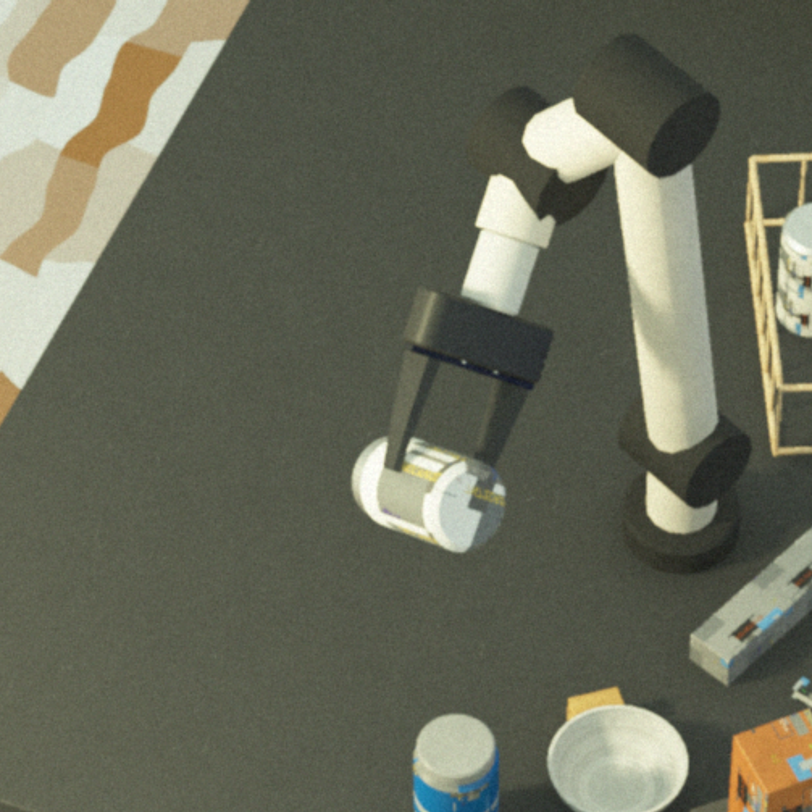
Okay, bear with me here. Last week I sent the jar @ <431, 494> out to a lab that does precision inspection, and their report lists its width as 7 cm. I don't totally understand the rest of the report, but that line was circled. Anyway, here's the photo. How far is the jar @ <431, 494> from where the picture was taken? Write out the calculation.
Physical size ≈ 7.0 cm, as given
Opposite edges: (413, 535), (443, 450)
Apparent size = sqrt((443 - 413)^2 + (535 - 450)^2) = 90 px
Focal length ≈ 5070 px
Distance from the camera = focal length * physical size / apparent size = 5070 * 7.0 / 90 = 394.3 cm
